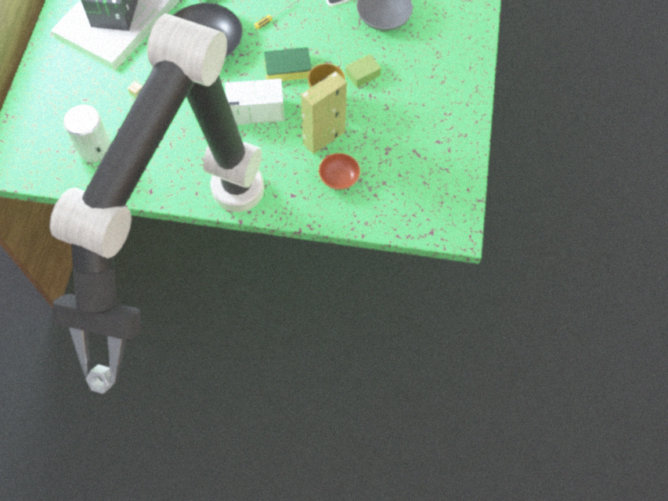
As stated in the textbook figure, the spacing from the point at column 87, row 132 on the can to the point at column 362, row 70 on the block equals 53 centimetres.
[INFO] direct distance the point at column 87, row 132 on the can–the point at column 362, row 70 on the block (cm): 53
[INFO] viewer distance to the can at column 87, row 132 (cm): 139
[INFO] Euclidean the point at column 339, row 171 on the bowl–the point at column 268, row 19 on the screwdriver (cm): 38
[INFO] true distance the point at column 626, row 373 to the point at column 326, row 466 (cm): 75
